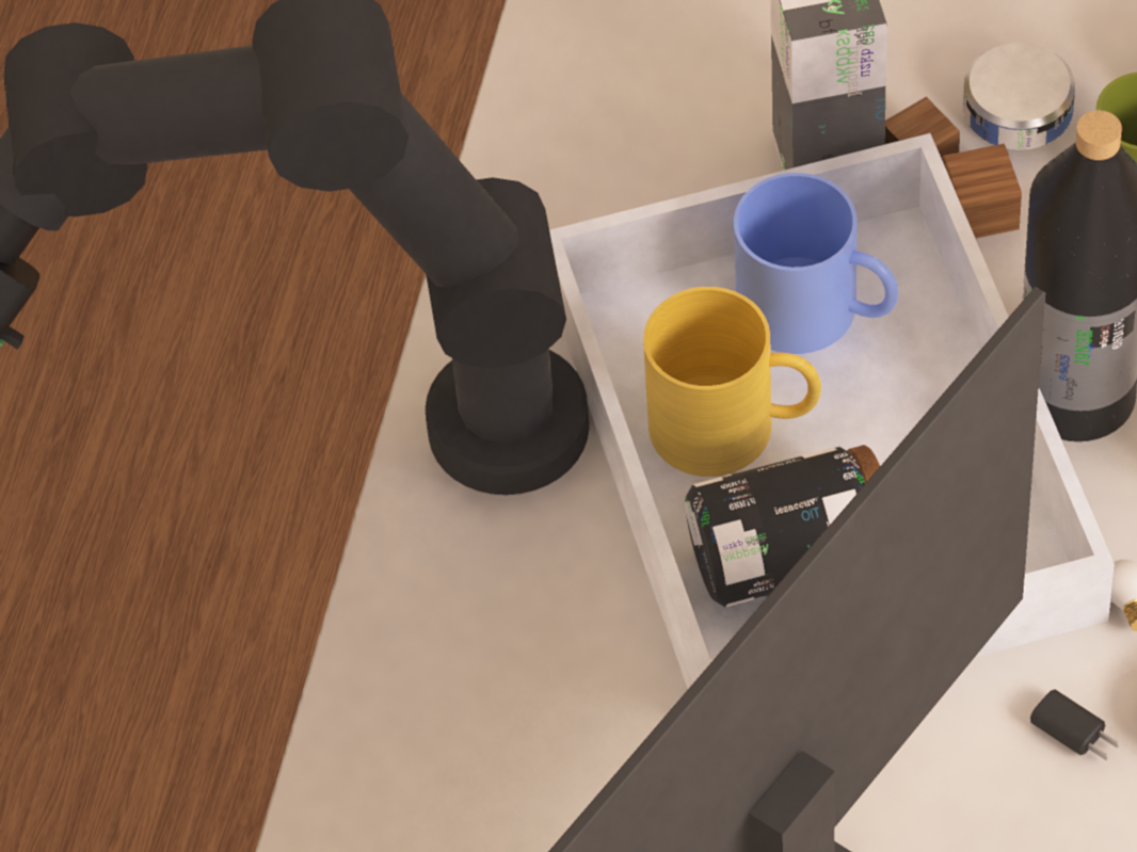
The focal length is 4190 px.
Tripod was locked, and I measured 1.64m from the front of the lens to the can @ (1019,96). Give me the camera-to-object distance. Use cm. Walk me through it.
Distance ≈ 164.0 cm (from the question)
There's nothing to calculate: the depth is 164.0 cm.
